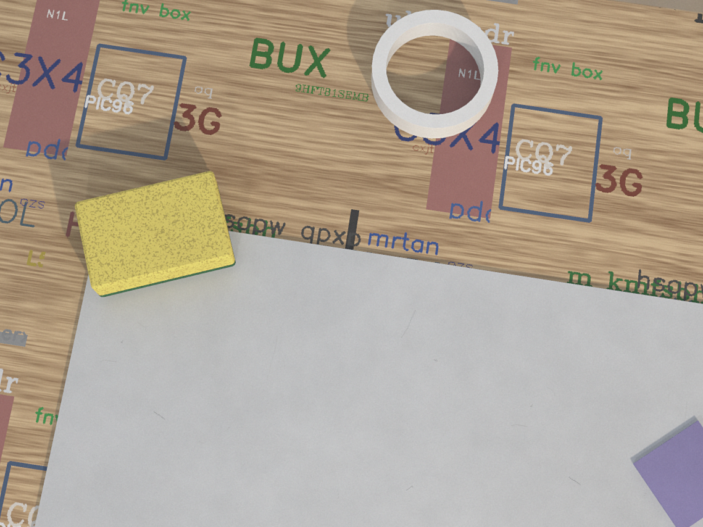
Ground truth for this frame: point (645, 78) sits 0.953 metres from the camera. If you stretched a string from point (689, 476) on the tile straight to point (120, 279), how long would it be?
0.439 metres

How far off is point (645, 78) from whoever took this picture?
0.953 metres

